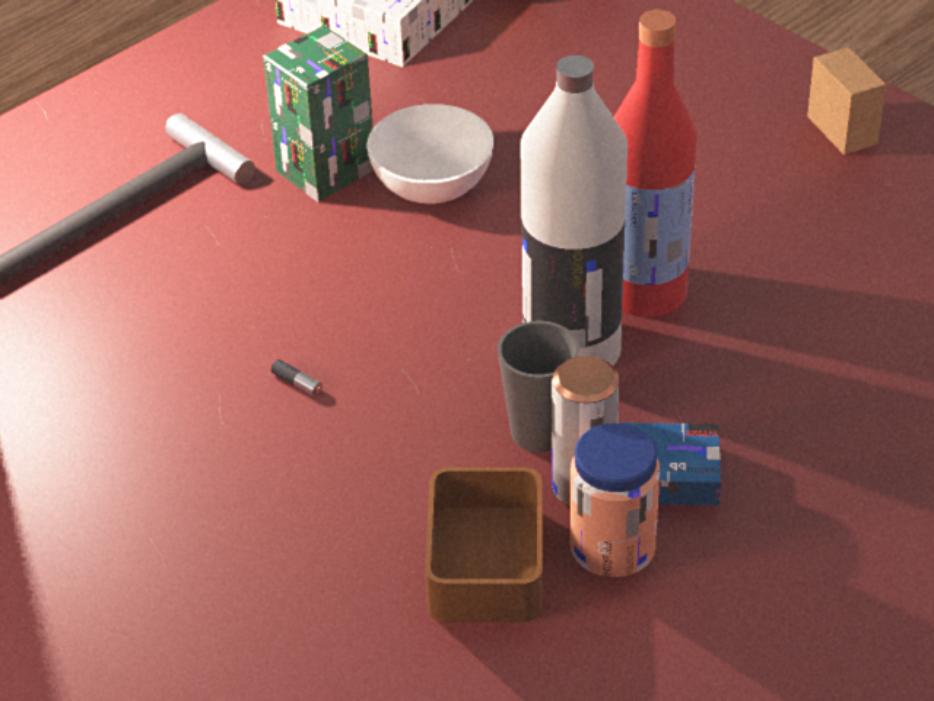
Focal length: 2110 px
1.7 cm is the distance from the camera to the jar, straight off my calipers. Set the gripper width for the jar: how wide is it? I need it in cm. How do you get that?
1.7 cm can't be right, so I'll go by the picture.
Depth ≈ 166.2 cm
Edges: (571, 500), (657, 500)
Size in pixels = 657 - 571 = 86 px
Physical size = depth × size in pixels / focal length = 166.2 × 86 / 2110 = 6.8 cm
